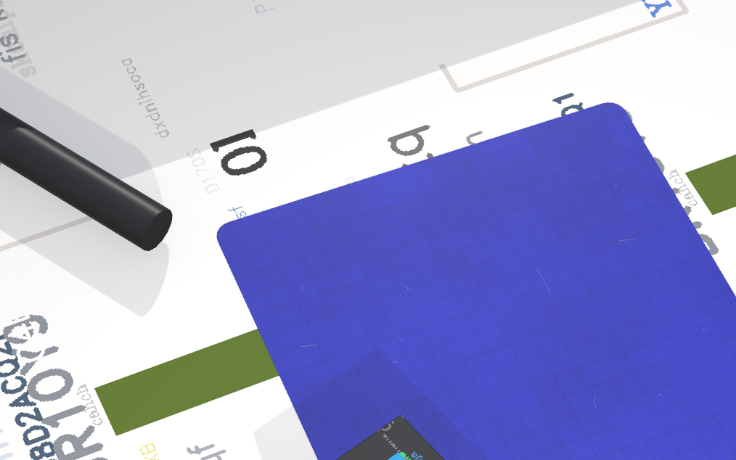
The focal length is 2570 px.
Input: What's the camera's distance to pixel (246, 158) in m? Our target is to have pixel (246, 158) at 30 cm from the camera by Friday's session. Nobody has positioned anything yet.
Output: 1.38m
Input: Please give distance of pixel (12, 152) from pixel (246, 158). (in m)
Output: 0.12m
